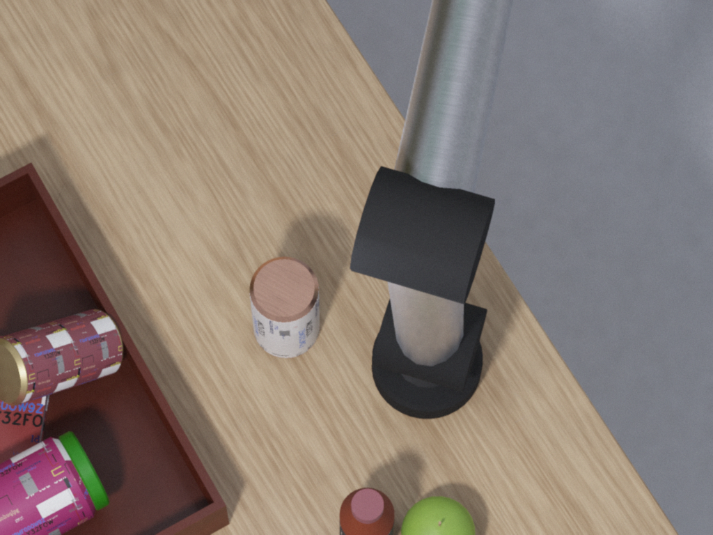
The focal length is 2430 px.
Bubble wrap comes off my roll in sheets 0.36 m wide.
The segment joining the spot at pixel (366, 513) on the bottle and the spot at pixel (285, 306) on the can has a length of 0.22 m.
